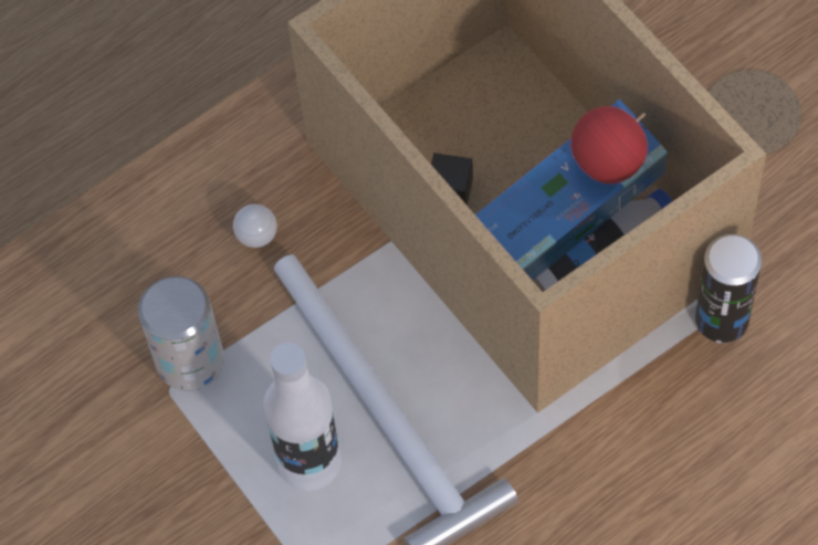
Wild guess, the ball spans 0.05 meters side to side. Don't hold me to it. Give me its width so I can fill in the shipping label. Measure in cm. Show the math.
Depth: about 226.1 cm
Edge pixels: (233, 226), (275, 226)
Size in the image = 275 - 233 = 42 px
Focal length: about 2310 px
Physical size = depth * size in the image / focal length = 226.1 * 42 / 2310 = 4.1 cm
